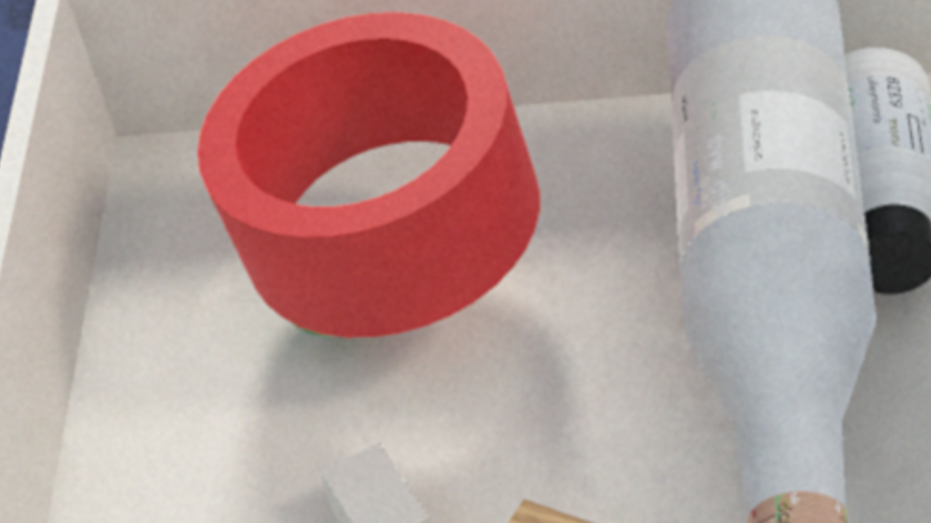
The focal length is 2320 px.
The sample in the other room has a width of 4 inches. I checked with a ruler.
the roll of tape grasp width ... 4 inches
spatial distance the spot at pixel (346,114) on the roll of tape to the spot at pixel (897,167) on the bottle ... 7 inches
